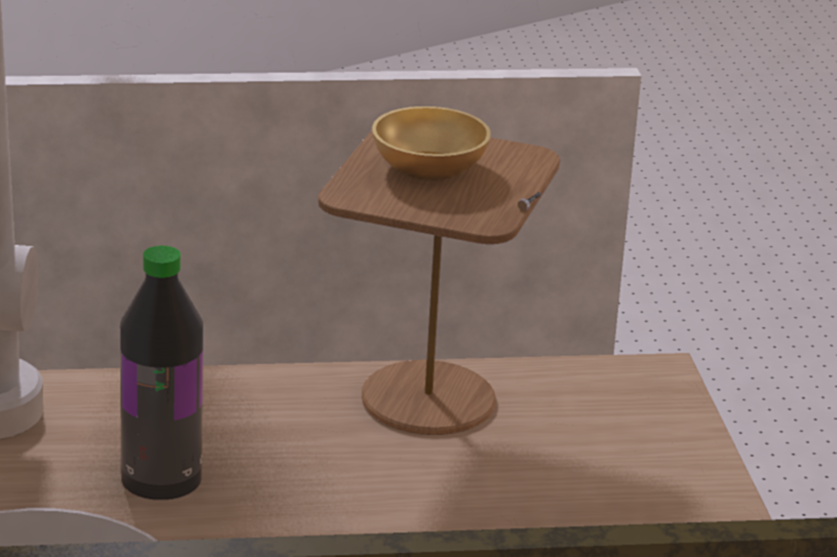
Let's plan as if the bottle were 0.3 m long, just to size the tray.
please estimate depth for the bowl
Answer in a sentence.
In camera coordinates, the bowl has a depth of 1.99 m.
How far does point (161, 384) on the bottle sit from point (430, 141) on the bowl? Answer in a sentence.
The segment joining point (430, 141) on the bowl and point (161, 384) on the bottle has a length of 0.33 m.
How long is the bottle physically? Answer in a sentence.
The overall length of the bottle works out to 0.22 m.
